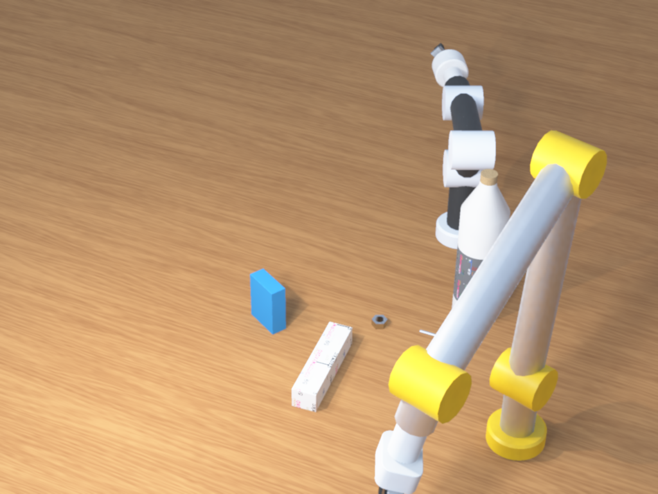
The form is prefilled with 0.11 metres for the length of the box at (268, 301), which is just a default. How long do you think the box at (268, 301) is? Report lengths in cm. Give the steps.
Distance from the camera ≈ 232.0 cm
Opposite edges: (267, 272), (269, 330)
Size in the image = sqrt((269 - 267)^2 + (330 - 272)^2) = 58 px
Focal length ≈ 1260 px
Actual size = distance from the camera * size in the image / focal length = 232.0 * 58 / 1260 = 10.7 cm
